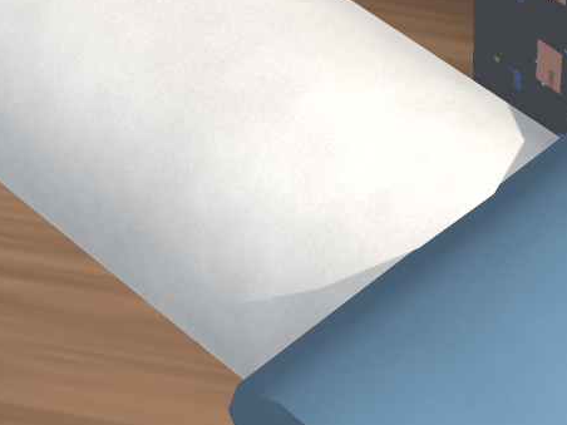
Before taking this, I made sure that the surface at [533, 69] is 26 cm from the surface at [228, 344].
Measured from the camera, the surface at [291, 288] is 58 cm away.
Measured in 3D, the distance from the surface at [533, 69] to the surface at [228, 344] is 26 cm.
